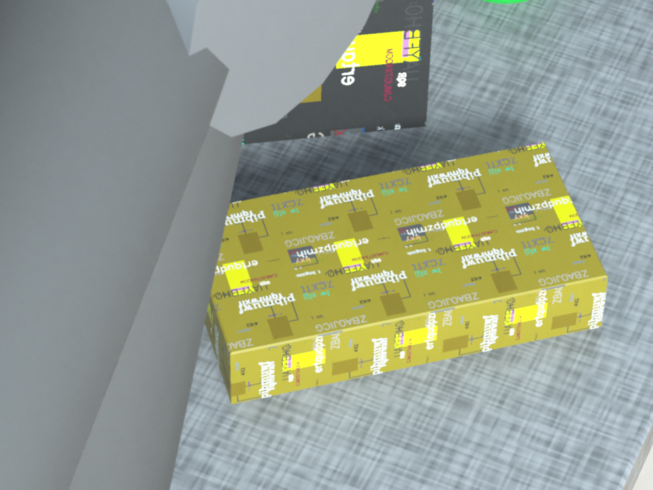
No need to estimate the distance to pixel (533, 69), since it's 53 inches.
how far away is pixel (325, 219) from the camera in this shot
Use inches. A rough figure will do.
48

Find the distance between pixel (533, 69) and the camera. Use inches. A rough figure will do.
53

